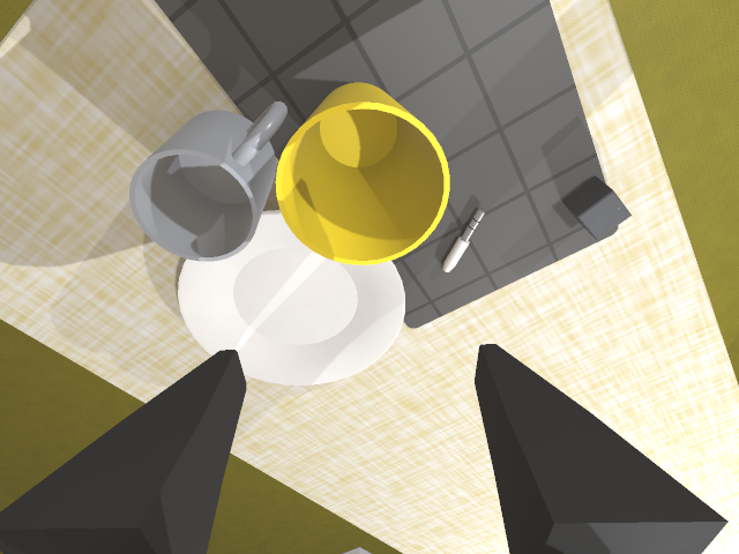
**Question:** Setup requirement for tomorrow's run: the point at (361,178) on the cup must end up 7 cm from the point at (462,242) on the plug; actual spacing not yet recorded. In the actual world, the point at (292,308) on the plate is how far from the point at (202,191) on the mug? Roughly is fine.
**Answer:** 13 cm

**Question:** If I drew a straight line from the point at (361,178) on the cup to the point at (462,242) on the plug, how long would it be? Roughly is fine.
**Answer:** 11 cm

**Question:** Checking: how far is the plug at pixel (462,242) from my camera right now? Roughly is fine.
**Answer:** 36 cm

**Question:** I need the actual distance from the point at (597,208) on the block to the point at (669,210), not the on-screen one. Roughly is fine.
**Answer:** 9 cm

